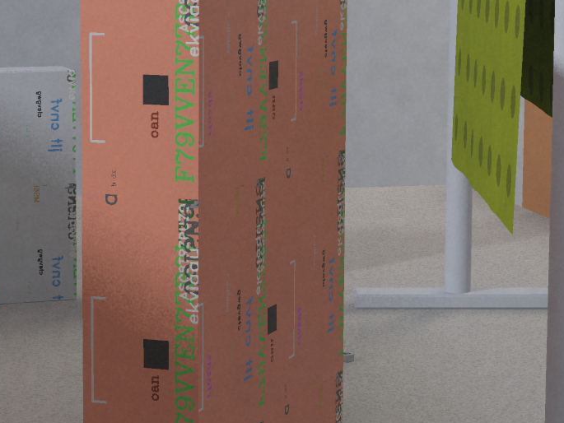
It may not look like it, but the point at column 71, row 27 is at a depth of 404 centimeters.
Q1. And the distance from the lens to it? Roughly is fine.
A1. 404 centimeters

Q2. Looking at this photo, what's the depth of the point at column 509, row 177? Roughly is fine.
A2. 98 centimeters

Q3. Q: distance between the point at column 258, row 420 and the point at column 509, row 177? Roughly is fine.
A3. 23 centimeters

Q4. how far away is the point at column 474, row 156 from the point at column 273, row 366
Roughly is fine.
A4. 33 centimeters

